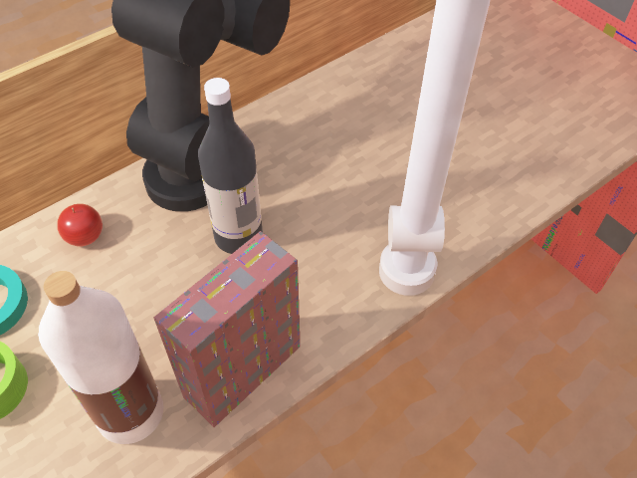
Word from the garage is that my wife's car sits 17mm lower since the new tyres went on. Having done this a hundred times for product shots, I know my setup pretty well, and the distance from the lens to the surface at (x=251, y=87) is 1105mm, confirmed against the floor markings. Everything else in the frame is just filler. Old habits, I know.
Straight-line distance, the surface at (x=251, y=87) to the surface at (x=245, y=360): 606mm.
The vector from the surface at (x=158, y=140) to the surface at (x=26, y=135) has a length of 264mm.
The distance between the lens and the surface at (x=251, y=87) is 1105mm.
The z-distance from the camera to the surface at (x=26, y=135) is 894mm.
